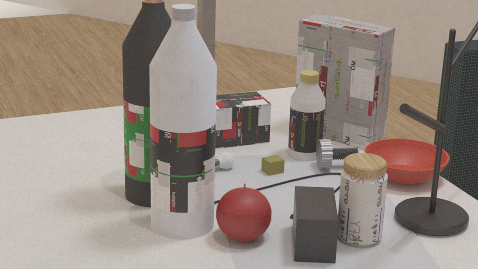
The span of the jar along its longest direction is 12 centimetres.
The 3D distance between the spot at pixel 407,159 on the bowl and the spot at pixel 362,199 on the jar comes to 32 centimetres.
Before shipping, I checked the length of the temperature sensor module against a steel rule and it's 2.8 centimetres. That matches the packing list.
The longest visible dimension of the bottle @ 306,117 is 15 centimetres.
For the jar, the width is 6 centimetres.
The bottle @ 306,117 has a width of 6 centimetres.
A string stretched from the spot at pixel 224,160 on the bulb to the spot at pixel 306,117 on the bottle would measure 15 centimetres.
